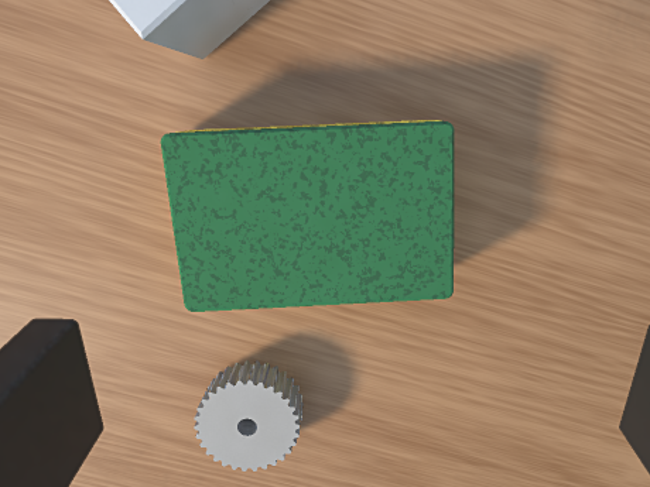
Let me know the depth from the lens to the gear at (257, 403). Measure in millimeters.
Maybe 203 millimeters.
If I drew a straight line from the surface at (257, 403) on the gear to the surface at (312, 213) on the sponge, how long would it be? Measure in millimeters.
I'd say 83 millimeters.
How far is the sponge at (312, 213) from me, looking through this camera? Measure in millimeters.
Its depth is about 172 millimeters.
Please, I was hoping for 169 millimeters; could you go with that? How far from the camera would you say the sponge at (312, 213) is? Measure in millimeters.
Maybe 172 millimeters.
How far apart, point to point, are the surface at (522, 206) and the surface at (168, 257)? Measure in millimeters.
Around 142 millimeters, point to point.
